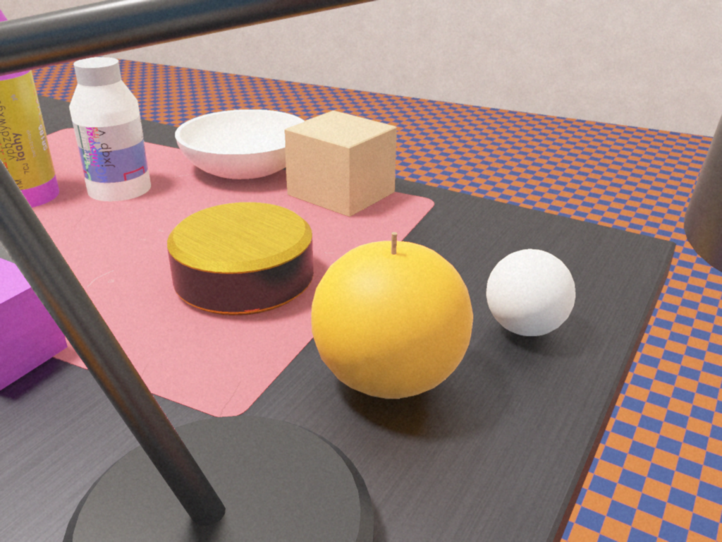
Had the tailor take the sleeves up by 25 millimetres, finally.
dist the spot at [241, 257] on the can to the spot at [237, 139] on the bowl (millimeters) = 258
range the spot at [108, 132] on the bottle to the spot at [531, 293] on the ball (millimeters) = 325
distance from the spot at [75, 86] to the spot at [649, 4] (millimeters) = 2429
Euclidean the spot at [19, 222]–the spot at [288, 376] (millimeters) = 182
